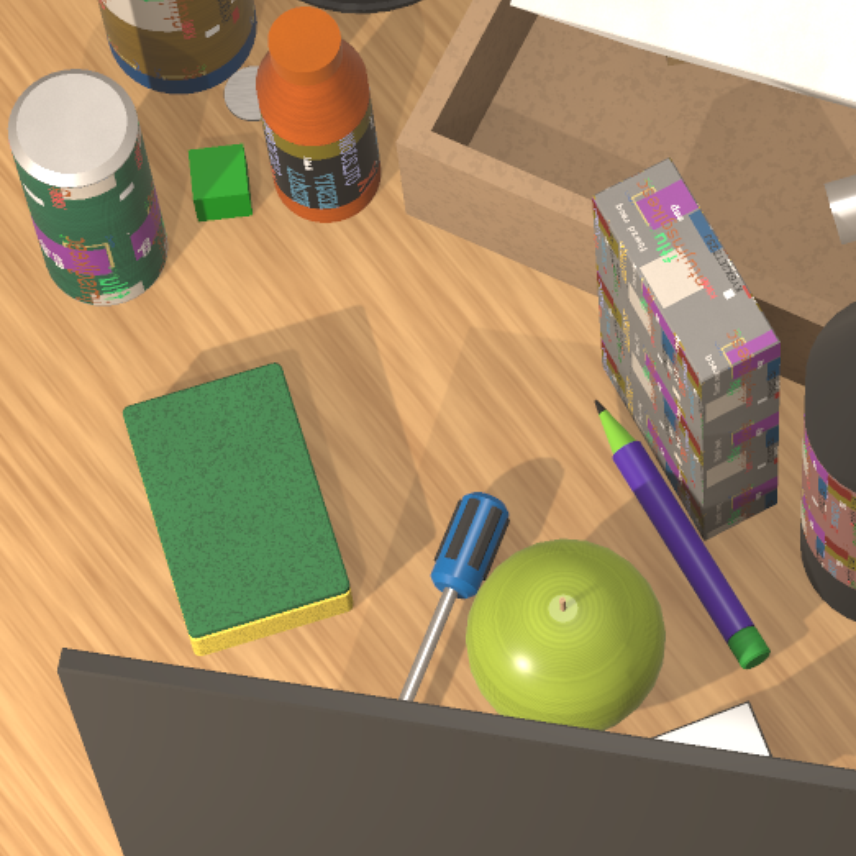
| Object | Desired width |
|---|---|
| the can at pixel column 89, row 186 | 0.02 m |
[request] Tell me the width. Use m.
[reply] 0.05 m
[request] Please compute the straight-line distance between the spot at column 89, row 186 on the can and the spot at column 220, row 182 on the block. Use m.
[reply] 0.12 m
